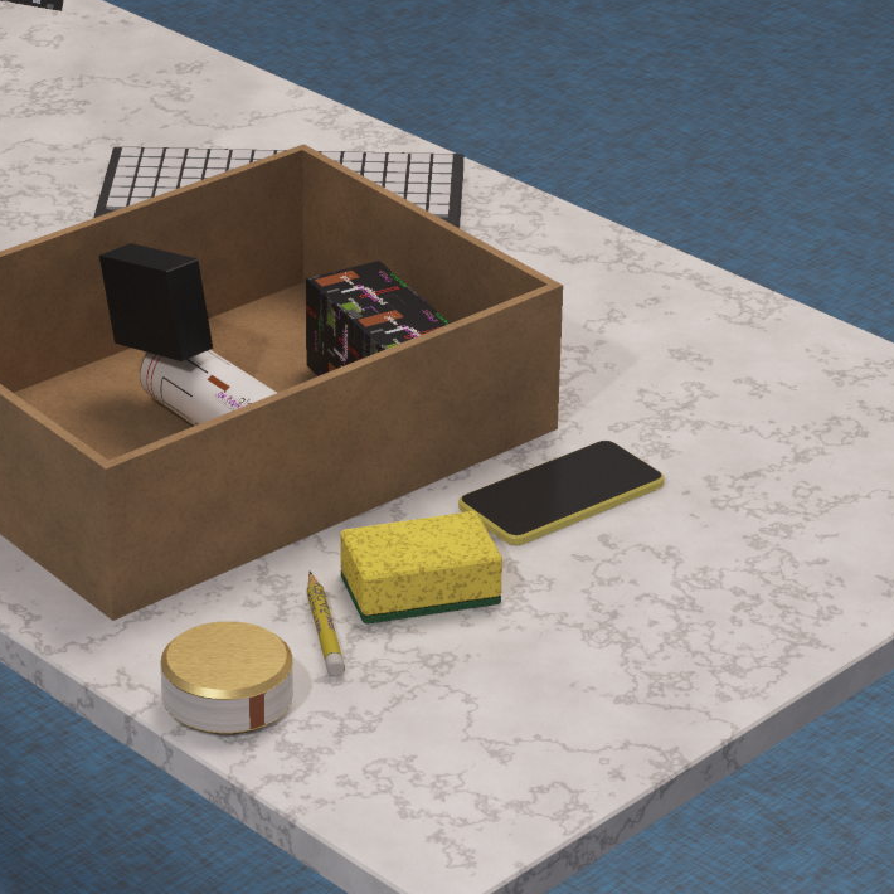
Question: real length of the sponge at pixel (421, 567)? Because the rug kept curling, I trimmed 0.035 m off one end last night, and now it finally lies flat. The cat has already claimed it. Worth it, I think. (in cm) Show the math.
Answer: Distance: about 213.0 cm
Edge pixels: (342, 578), (500, 555)
Apparent size = sqrt((500 - 342)^2 + (578 - 555)^2) = 160 px
Focal length: about 3180 px
Actual size = distance * apparent size / focal length = 213.0 * 160 / 3180 = 10.7 cm
